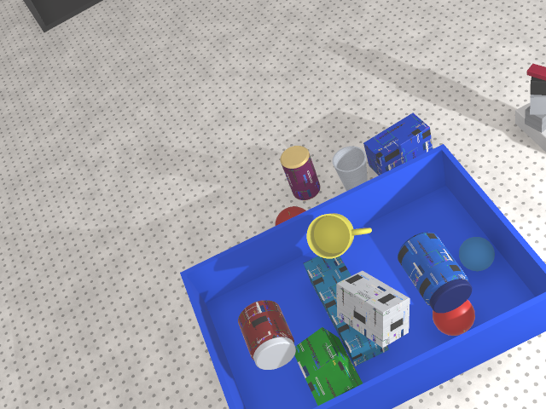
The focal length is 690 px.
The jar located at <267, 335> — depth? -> 124 centimeters.
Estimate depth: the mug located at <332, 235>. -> 138 centimeters.
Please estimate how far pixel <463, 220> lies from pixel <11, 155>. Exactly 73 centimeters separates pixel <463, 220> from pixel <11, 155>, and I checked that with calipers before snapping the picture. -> 73 centimeters.
